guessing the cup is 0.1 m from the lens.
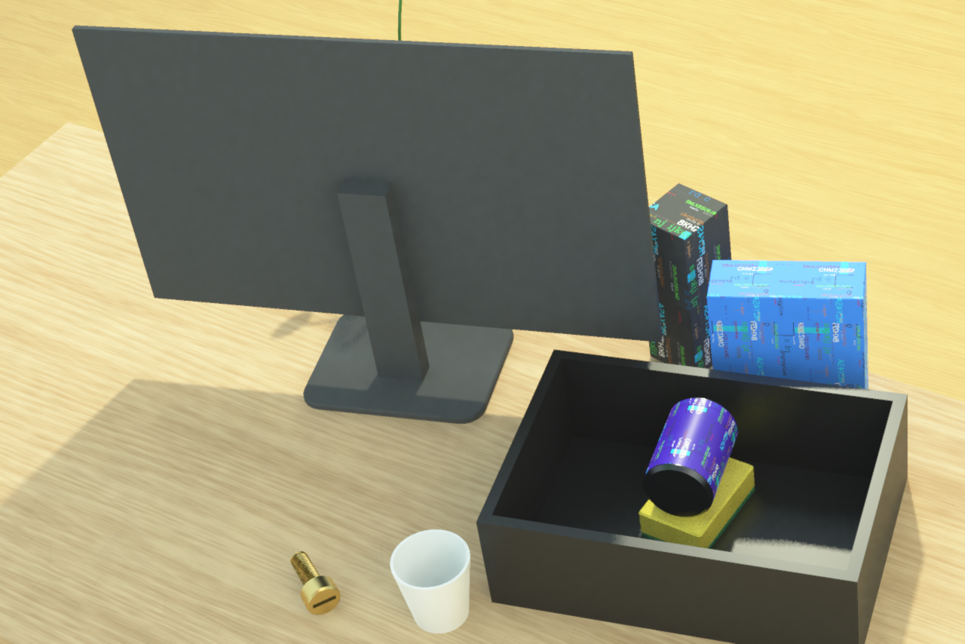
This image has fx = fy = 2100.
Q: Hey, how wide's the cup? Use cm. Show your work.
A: Depth ≈ 210.0 cm
Edges: (396, 581), (469, 581)
Size in the image = 469 − 396 = 73 px
Actual size = depth × size in the image / focal length = 210.0 × 73 / 2100 = 7.3 cm
